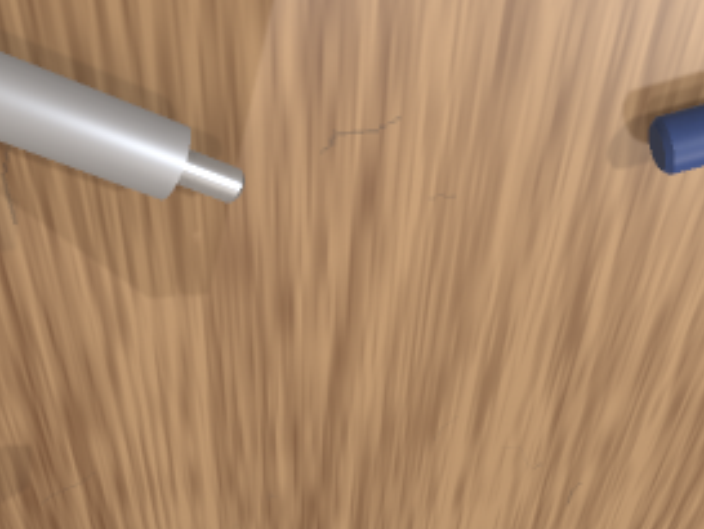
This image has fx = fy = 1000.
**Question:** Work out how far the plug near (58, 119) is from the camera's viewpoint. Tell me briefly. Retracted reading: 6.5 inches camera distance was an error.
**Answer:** 5.3 inches, roughly.

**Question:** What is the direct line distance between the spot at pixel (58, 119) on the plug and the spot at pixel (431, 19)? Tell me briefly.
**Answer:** Just about 2.1 inches.

